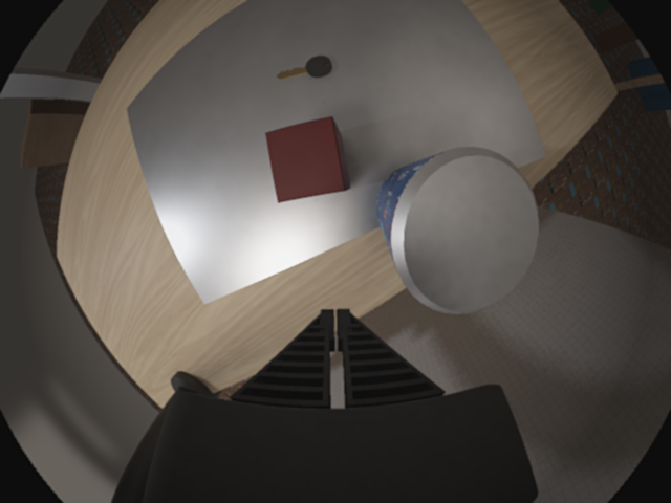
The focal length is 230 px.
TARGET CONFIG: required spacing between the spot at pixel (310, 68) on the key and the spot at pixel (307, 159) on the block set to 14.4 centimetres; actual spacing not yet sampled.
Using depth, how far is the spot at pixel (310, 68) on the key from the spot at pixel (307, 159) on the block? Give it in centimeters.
11
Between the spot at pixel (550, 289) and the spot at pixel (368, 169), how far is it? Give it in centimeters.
47.2
